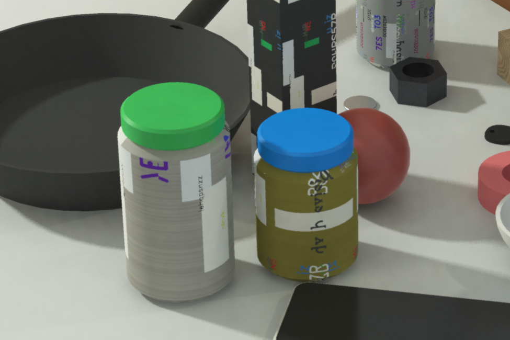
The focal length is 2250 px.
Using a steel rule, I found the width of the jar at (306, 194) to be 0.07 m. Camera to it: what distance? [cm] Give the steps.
Actual size = 7.0 cm, as given
Edges: (255, 195), (357, 194)
Size in the image = √((357 - 255)² + (195 - 194)²) = 102 px
Distance = focal length × actual size / size in the image = 2250 × 7.0 / 102 = 154.4 cm
